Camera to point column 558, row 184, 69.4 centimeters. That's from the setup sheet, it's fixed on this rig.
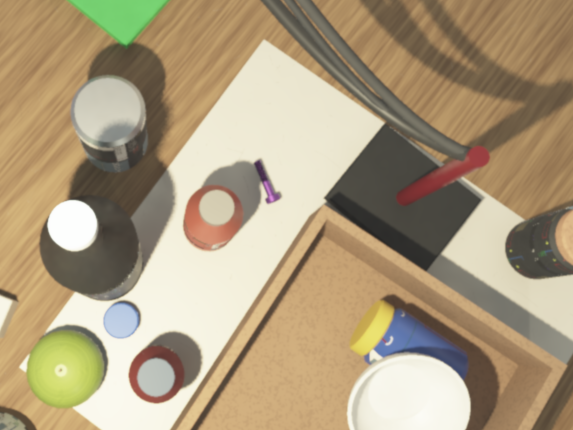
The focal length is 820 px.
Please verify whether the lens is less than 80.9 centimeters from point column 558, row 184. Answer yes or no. Yes
